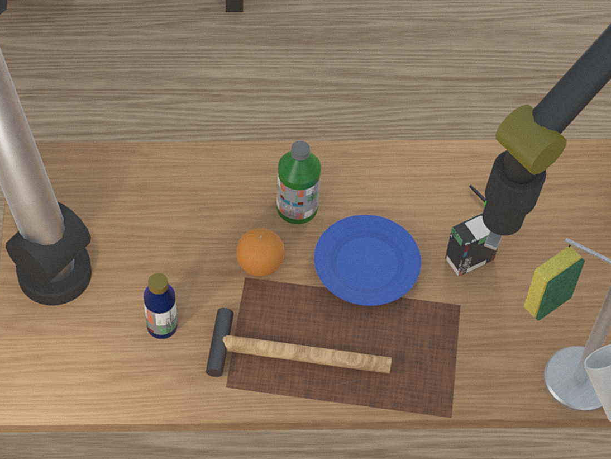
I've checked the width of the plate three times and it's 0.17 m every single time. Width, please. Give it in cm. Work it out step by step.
True size: about 17.0 cm (given)
Answer: 17.0 cm
